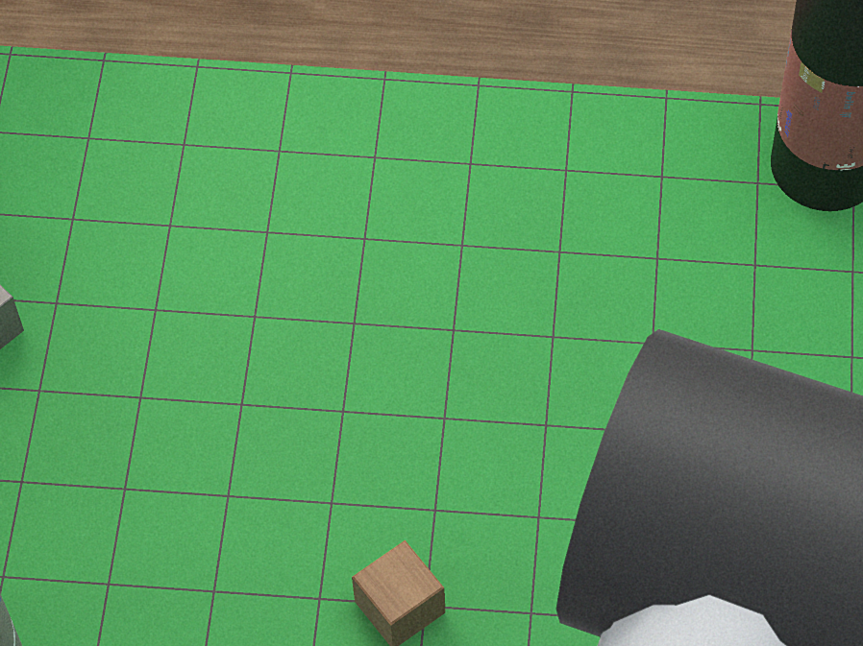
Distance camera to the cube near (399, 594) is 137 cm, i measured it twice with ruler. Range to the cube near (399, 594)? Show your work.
Depth = 137.0 cm (as stated)
So the depth is 137.0 cm.
